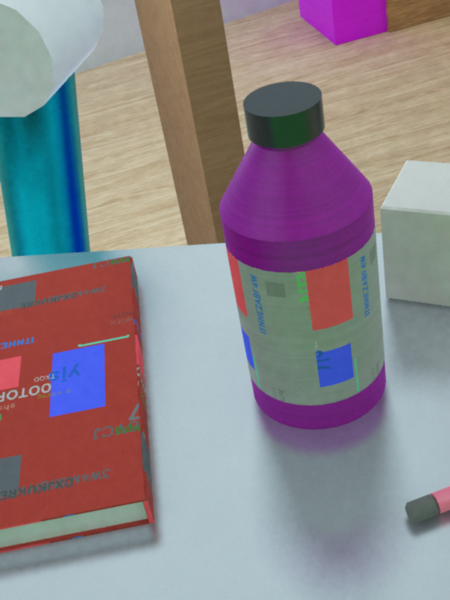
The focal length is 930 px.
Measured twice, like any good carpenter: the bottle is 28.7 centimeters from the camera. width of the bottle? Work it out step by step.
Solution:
Depth ≈ 28.7 cm (given)
Edges: (228, 261), (377, 249)
Span in pixels = sqrt((377 - 228)^2 + (261 - 249)^2) = 149 px
True span = depth * span in pixels / focal length = 28.7 * 149 / 930 = 4.6 cm
